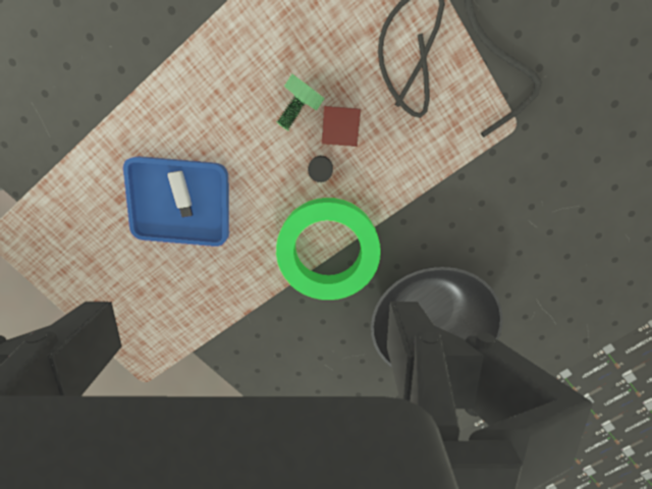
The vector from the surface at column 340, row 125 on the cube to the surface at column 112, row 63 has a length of 0.239 m.
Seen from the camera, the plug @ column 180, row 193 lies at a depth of 0.411 m.
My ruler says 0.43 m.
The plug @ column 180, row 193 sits 0.43 m from the camera.
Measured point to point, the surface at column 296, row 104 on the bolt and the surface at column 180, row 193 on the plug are 0.167 m apart.
